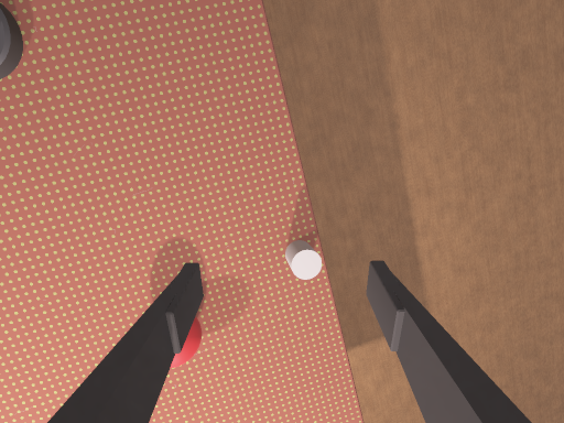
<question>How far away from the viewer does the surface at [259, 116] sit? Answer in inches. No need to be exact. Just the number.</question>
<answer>14</answer>
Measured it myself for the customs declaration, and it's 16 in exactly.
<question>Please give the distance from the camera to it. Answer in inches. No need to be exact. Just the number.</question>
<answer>16</answer>
